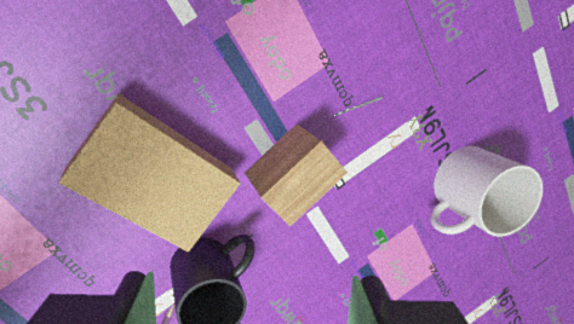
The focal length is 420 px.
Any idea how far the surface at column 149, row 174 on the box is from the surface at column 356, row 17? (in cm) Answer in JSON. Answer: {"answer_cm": 27.1}
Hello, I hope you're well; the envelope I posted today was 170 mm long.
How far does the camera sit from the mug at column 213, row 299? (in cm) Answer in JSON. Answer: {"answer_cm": 47.7}
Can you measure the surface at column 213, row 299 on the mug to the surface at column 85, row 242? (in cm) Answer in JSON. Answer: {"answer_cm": 15.4}
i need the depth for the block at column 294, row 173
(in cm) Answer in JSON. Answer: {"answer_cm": 40.9}
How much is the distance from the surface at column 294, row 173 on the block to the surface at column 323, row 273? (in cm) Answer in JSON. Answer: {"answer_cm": 20.1}
